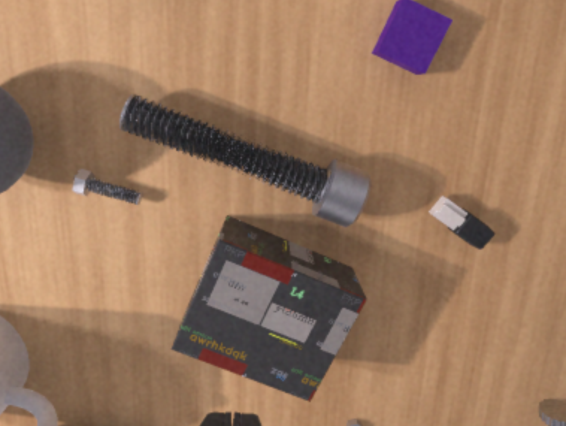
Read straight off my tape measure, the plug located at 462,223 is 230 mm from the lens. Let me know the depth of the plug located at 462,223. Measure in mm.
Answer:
You said it's 230 mm.
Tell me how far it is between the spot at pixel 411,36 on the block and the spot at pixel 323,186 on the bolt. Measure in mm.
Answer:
82 mm
